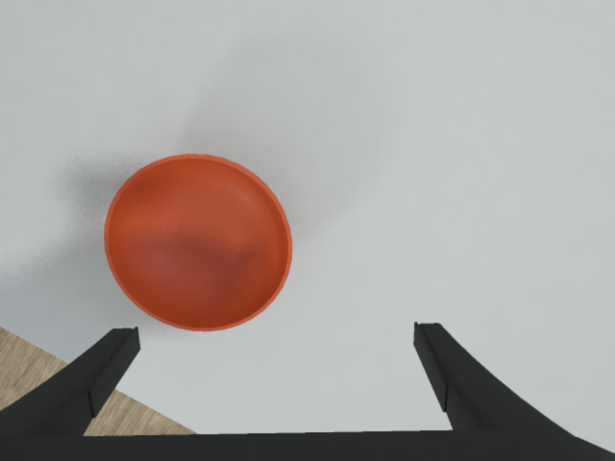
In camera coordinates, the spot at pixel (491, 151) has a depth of 0.36 m.
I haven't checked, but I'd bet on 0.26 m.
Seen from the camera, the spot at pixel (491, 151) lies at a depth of 0.36 m.
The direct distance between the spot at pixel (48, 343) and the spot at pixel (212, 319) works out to 0.16 m.
